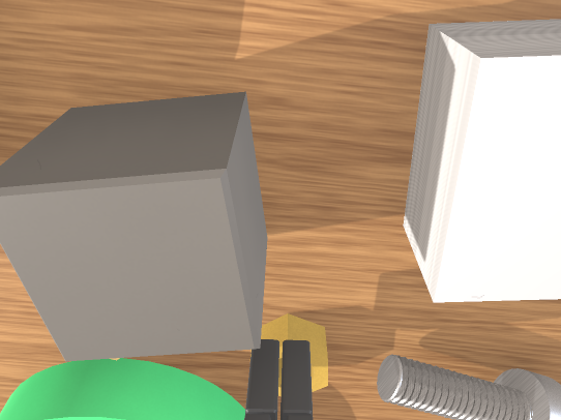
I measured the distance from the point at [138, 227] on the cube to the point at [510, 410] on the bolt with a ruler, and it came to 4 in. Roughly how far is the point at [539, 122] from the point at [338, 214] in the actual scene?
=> 1.7 in
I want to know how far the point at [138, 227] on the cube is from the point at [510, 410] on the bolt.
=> 4 in
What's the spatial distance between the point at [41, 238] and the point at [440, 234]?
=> 2.3 in
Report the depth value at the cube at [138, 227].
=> 2.3 in
